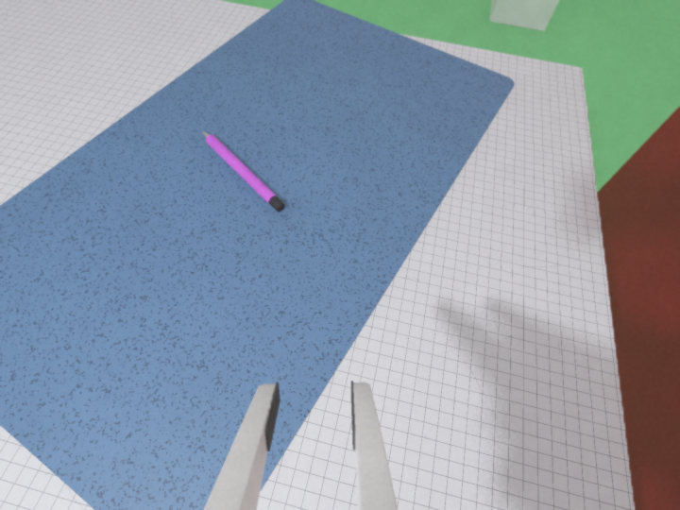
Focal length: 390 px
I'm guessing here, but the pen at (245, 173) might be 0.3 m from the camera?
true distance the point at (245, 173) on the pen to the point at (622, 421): 0.377 m.
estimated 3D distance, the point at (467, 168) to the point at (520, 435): 0.258 m.
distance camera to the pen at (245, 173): 0.383 m.
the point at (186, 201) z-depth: 0.374 m.
